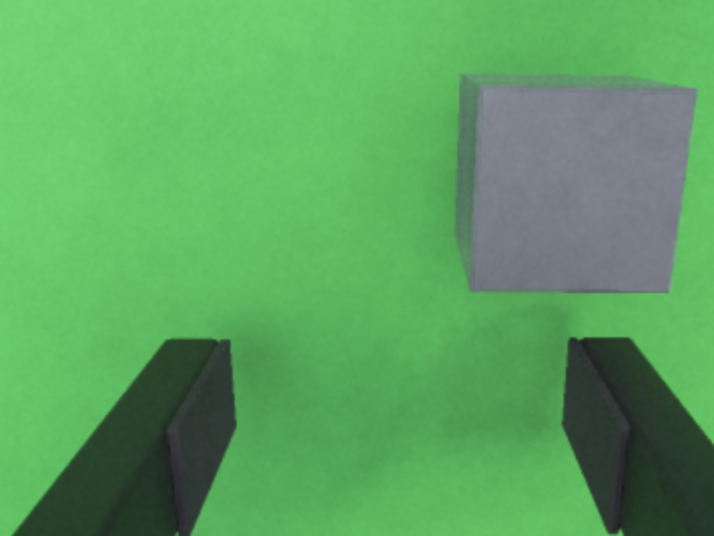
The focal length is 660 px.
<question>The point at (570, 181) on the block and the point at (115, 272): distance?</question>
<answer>10.2 cm</answer>
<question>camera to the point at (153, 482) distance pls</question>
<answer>9.5 cm</answer>
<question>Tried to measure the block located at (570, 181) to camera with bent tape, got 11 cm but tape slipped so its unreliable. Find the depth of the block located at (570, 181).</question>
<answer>10.4 cm</answer>
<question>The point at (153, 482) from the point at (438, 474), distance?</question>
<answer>8.8 cm</answer>
